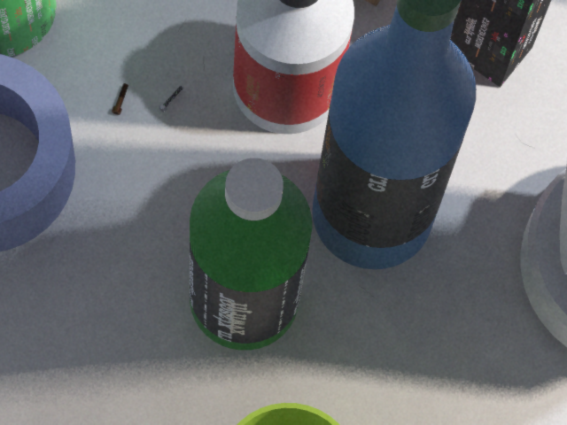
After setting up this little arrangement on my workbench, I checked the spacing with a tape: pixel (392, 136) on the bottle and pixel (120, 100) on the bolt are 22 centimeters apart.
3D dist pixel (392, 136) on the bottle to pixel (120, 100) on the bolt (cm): 22
